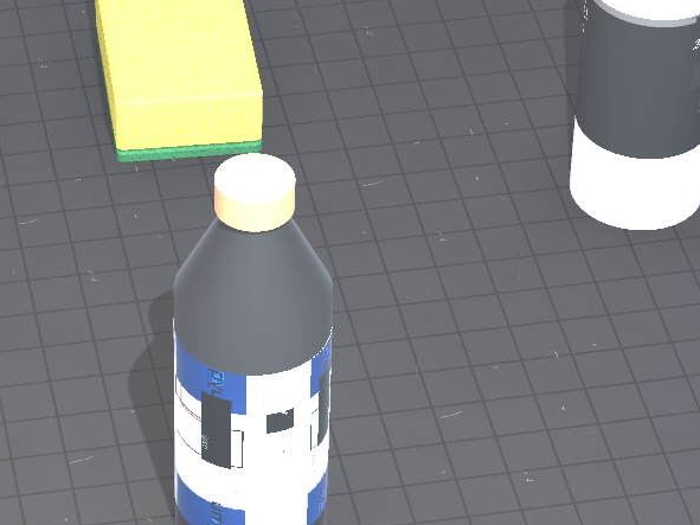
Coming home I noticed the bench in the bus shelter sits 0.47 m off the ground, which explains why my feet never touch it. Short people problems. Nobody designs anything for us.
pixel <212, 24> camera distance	1.61 m
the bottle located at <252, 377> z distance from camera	1.33 m
